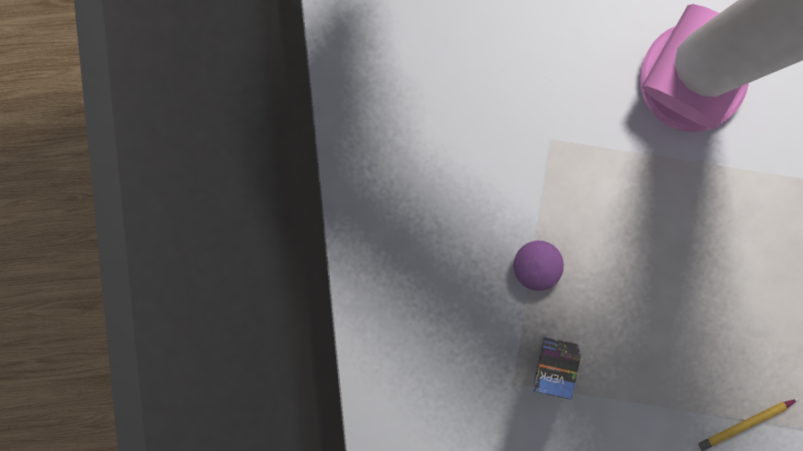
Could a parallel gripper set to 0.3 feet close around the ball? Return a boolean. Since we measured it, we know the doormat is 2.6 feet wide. True
